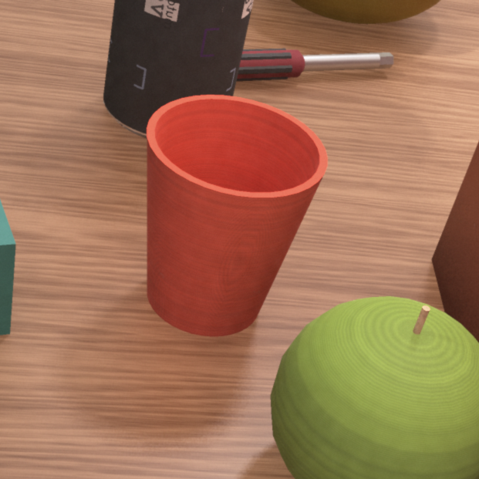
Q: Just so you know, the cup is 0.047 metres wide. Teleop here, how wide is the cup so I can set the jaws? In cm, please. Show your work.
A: Physical span = 4.7 cm (as stated)
There's nothing to calculate: the width is 4.7 cm.
